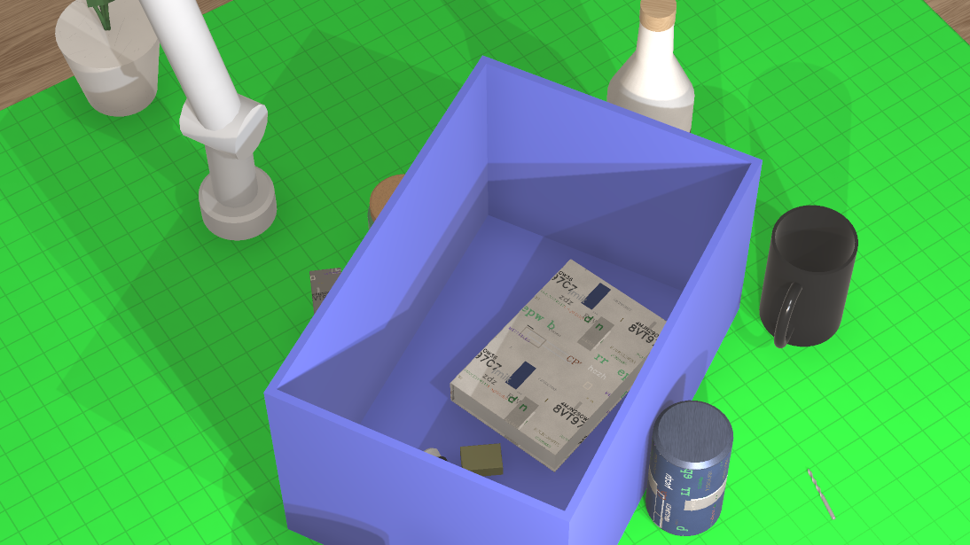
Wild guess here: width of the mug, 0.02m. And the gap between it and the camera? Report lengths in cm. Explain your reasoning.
True size ≈ 7.4 cm
Edges: (765, 270), (848, 285)
Size in pixels = √((848 − 765)² + (285 − 270)²) = 84 px
Focal length ≈ 2170 px
Depth = focal length × true size / size in pixels = 2170 × 7.4 / 84 = 191.2 cm
